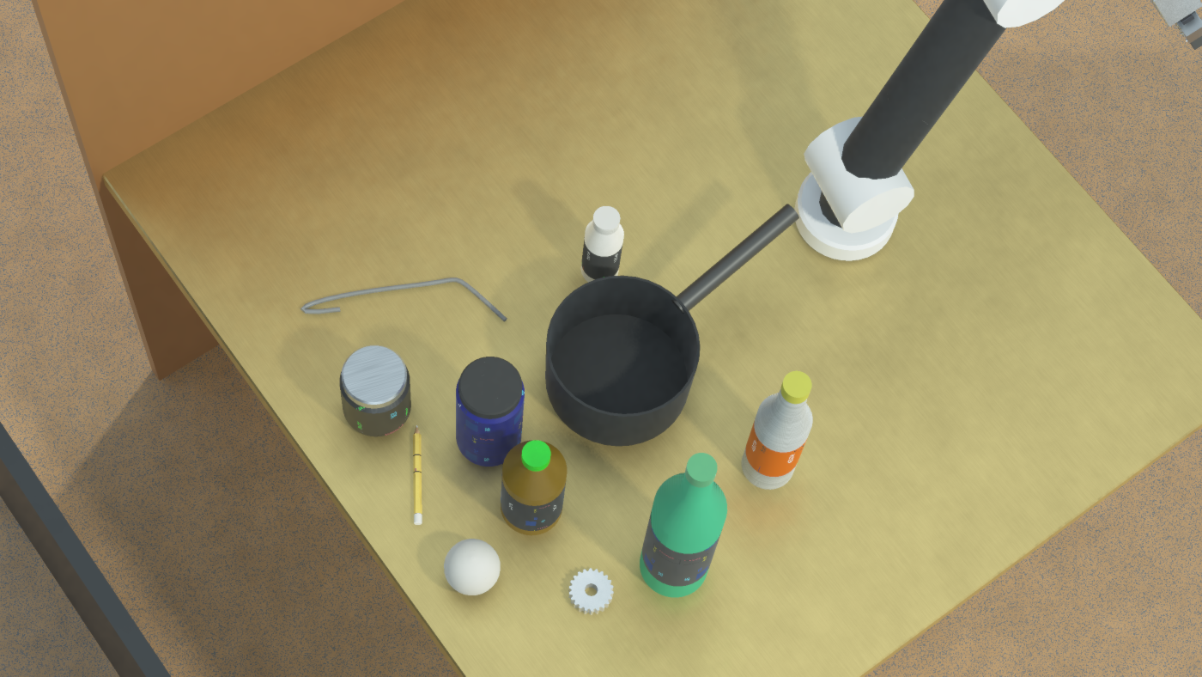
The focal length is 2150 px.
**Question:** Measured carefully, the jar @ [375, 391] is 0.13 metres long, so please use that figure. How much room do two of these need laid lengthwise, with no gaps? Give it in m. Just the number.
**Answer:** 0.26

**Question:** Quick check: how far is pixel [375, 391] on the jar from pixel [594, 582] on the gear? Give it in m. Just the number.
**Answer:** 0.39

